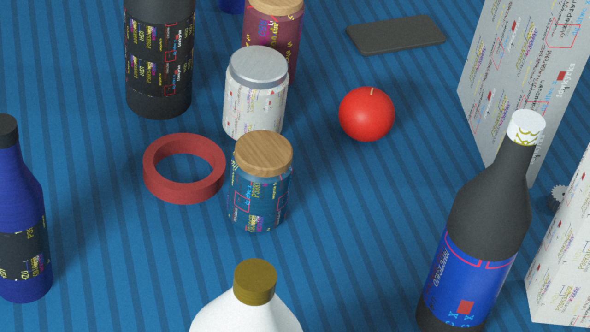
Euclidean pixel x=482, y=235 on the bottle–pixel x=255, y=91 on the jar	0.373 m
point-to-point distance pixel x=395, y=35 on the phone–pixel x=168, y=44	0.411 m
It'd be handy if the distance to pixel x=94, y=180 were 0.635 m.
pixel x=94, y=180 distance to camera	1.084 m
